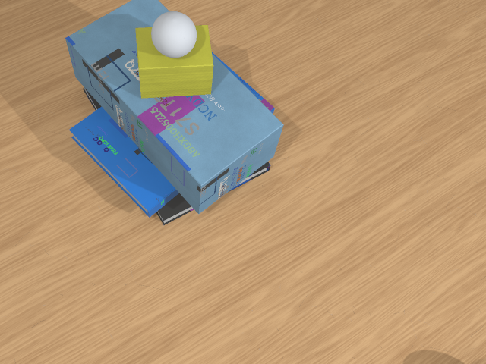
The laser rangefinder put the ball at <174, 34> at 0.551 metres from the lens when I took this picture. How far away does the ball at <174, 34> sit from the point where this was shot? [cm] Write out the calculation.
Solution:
Depth = 55.1 cm (as stated)
Answer: 55.1 cm
